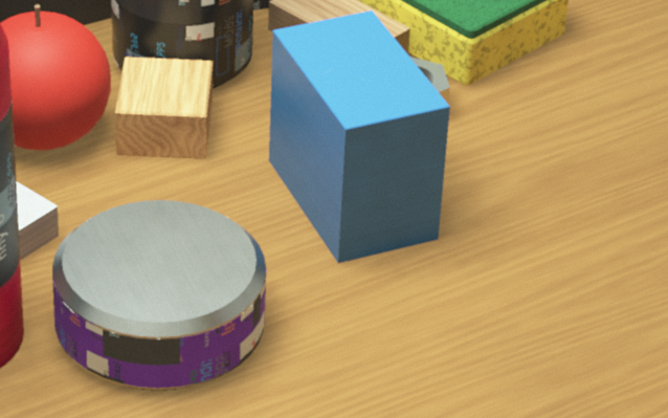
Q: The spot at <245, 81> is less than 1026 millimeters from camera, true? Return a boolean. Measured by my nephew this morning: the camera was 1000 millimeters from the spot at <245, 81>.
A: true
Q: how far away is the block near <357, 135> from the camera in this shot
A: 864 millimeters
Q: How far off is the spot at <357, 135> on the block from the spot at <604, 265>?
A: 120 millimeters
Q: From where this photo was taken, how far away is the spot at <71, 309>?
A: 825 millimeters
